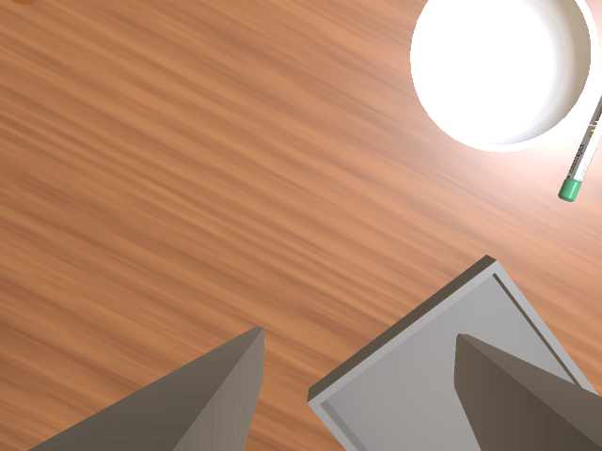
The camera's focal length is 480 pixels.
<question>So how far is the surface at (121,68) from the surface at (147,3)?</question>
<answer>1.3 inches</answer>
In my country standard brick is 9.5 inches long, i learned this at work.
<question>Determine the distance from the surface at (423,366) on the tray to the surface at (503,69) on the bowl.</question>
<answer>5.9 inches</answer>
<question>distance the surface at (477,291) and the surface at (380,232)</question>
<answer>2.2 inches</answer>
